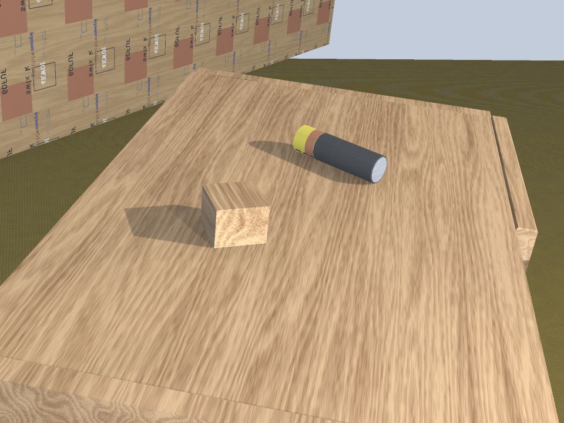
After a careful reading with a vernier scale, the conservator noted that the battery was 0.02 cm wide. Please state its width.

That 0.02 cm doesn't fit this picture. I'd estimate 0.02 m.

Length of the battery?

roughly 0.072 m

